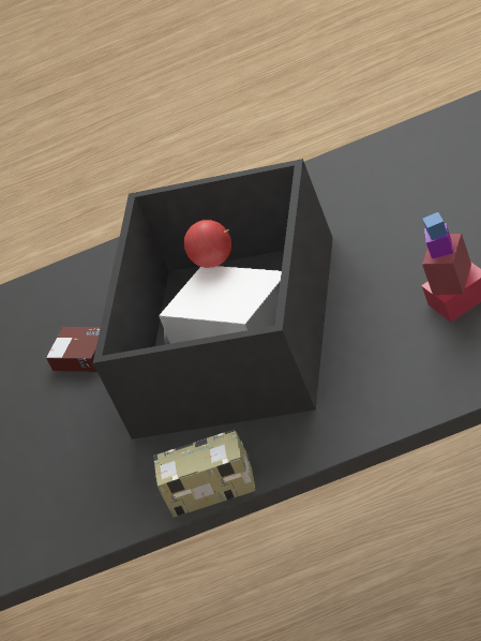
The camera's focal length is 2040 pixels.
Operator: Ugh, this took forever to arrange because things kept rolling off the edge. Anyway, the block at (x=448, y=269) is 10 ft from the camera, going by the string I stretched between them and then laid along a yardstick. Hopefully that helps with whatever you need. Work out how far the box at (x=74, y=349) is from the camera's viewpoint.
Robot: The depth is 10.8 ft.
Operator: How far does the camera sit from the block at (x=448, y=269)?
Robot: Depth: 10 ft.
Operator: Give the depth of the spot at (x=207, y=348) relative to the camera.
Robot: The camera is 9.8 ft from the spot at (x=207, y=348).
